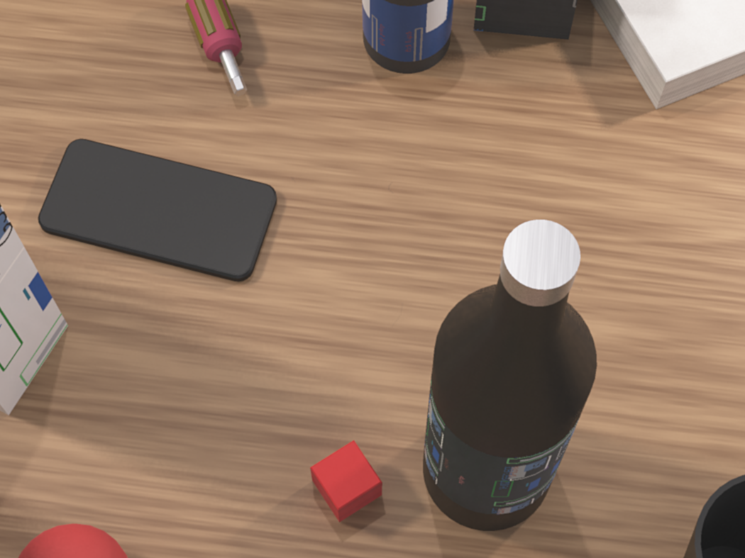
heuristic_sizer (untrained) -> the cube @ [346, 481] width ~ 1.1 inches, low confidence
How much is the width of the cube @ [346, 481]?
About 1.3 inches
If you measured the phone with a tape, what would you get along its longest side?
About 5.5 inches
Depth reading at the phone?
About 34.4 inches
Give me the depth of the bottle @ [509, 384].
About 23.9 inches
